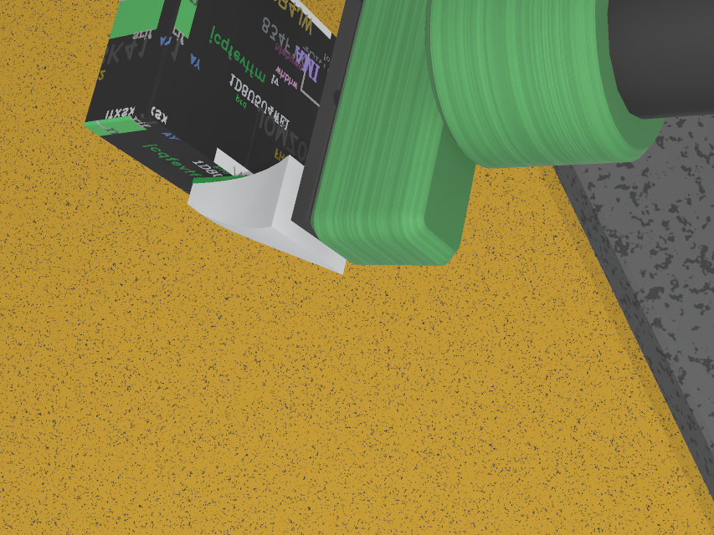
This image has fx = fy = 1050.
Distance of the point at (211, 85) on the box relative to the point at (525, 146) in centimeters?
Close to 10.1 centimeters.

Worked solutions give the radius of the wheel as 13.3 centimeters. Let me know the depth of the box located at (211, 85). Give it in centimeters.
It's about 31.3 centimeters away.

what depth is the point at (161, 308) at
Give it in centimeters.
I'd estimate 110.2 centimeters.

